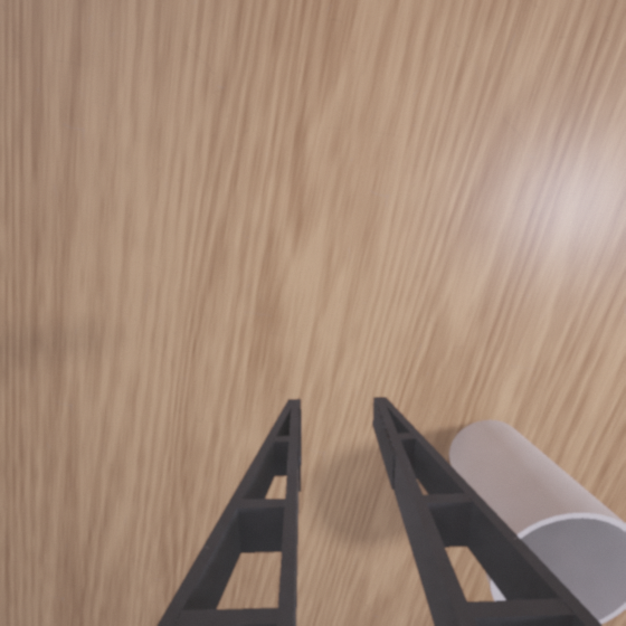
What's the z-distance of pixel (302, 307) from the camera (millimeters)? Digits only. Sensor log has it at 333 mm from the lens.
333
